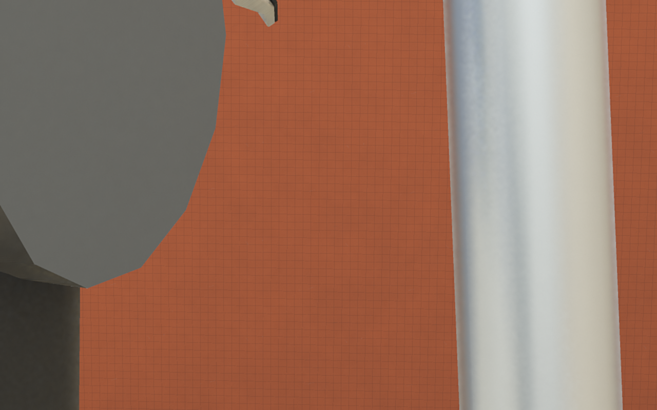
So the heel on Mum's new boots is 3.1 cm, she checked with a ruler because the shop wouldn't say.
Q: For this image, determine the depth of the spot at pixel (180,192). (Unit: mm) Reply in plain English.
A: In camera coordinates, the spot at pixel (180,192) has a depth of 363 millimetres.
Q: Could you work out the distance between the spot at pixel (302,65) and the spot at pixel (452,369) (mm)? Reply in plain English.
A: From the spot at pixel (302,65) to the spot at pixel (452,369) it is 538 millimetres.
